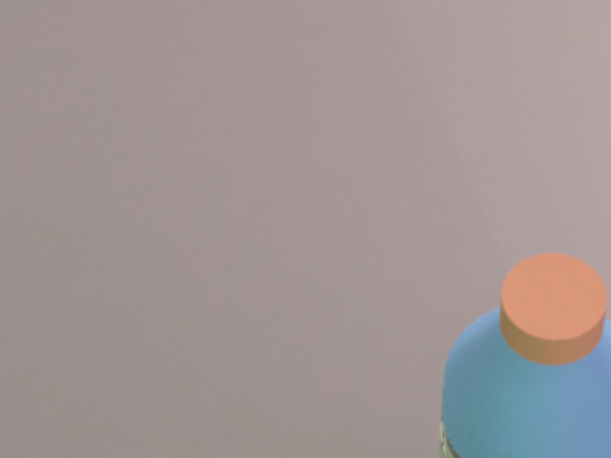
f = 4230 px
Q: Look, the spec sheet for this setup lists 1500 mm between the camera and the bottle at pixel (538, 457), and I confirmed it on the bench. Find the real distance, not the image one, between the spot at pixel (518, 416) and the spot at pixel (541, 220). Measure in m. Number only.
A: 0.24
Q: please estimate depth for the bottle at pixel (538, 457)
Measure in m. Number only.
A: 1.5
